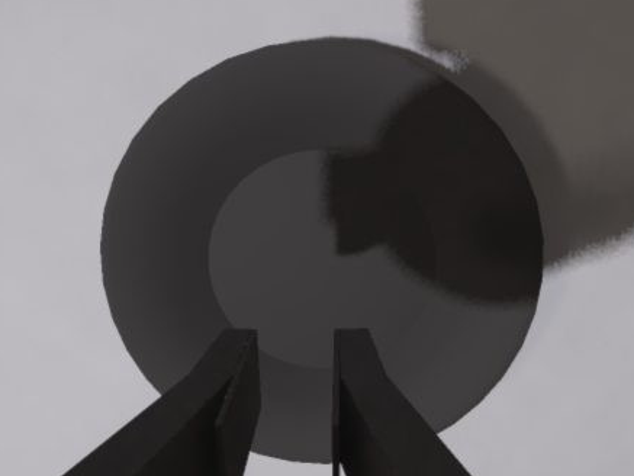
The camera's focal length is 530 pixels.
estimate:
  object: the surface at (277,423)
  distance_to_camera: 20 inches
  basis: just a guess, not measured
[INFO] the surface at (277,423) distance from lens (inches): 8
